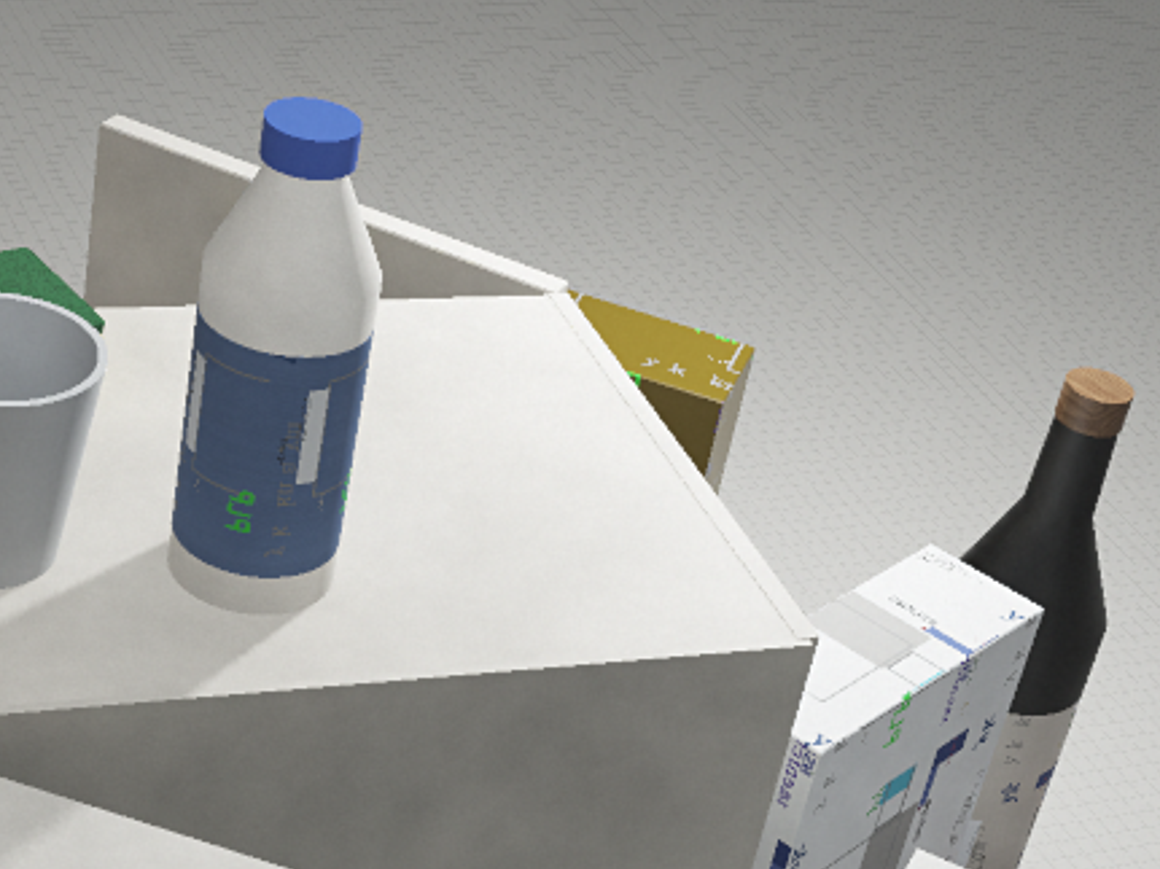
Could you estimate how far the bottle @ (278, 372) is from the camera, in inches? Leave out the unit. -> 31.8
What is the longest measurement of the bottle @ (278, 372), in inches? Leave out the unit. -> 6.7
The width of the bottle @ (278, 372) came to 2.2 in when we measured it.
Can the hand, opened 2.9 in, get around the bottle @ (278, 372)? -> yes
